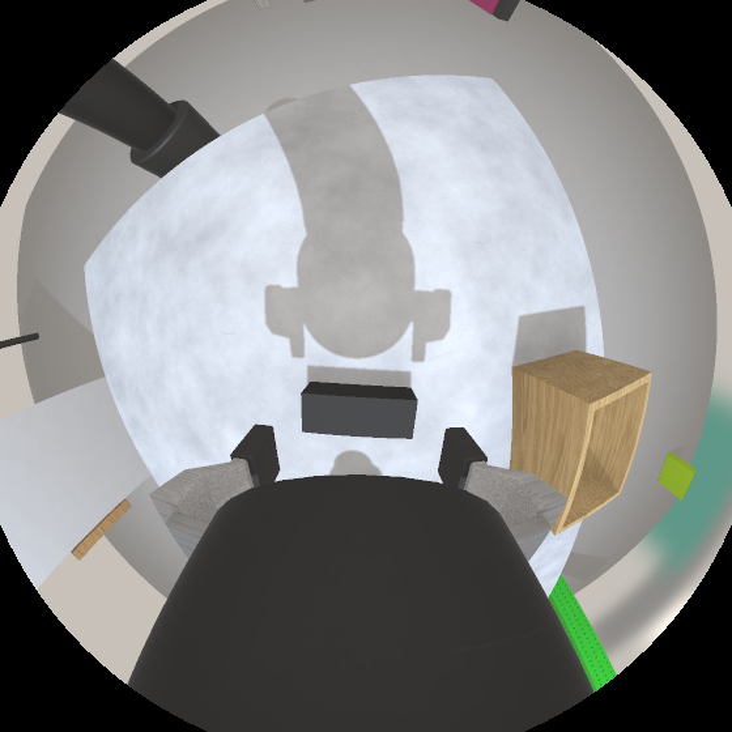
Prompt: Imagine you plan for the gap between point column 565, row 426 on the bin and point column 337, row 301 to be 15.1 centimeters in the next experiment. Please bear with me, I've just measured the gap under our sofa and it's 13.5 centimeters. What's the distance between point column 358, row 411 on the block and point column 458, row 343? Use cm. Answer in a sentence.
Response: It's about 8.7 centimeters.

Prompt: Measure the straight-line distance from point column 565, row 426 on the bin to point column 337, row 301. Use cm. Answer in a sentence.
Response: My estimate is 17.1 centimeters.

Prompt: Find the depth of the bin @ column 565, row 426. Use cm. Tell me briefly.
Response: About 11.3 centimeters from the camera.

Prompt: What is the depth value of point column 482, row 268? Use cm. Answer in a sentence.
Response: The depth is 16 centimeters.

